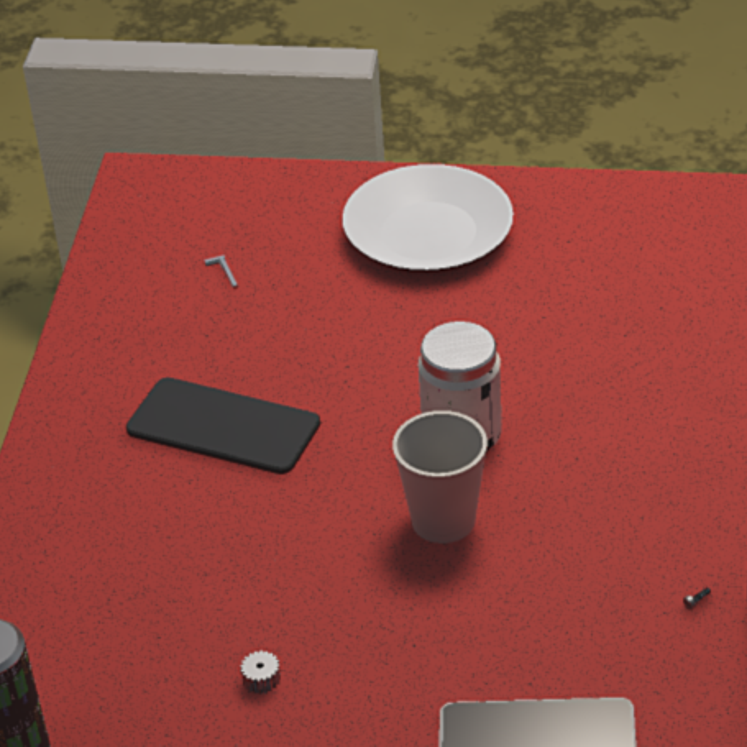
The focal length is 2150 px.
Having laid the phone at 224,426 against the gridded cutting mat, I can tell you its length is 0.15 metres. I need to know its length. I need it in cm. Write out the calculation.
Actual size = 15.0 cm (your figure)
No estimate is needed, so the answer is 15.0 cm.
